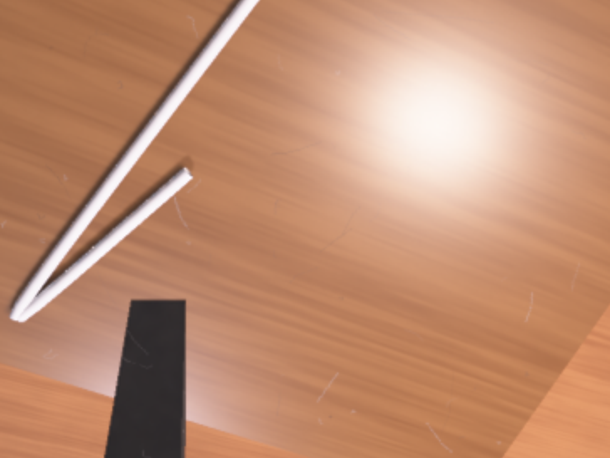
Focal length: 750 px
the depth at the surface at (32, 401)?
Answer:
Close to 427 mm.
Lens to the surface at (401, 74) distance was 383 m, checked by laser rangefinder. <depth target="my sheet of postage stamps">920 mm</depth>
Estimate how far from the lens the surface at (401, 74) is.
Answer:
I think there's been a mix-up: it looks like 383 mm, not 383 m.
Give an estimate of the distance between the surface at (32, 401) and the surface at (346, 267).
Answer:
Estimated: 199 mm.
